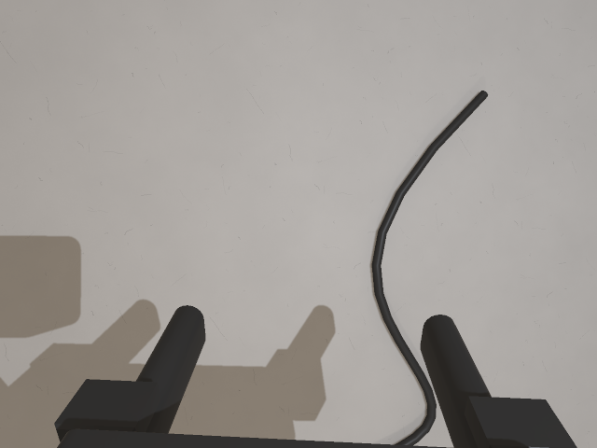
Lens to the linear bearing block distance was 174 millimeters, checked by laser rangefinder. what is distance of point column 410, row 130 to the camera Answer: That's 307 millimeters.
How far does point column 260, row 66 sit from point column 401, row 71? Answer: I'd say 107 millimeters.
